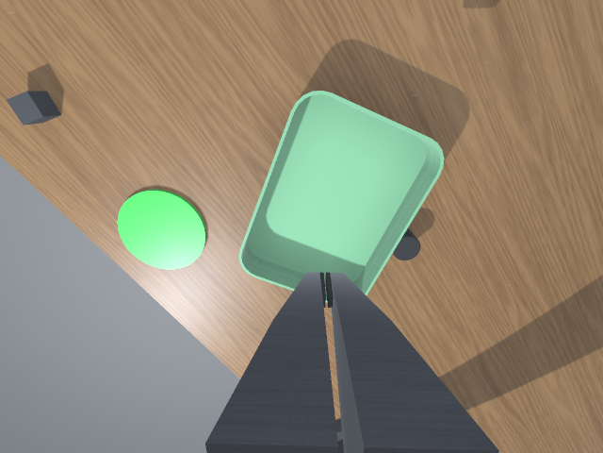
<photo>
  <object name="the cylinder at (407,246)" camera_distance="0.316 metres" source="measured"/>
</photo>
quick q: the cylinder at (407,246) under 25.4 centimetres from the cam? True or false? False.
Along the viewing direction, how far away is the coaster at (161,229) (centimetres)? That's 33.6 centimetres.
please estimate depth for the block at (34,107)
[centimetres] Depth: 26.9 centimetres.
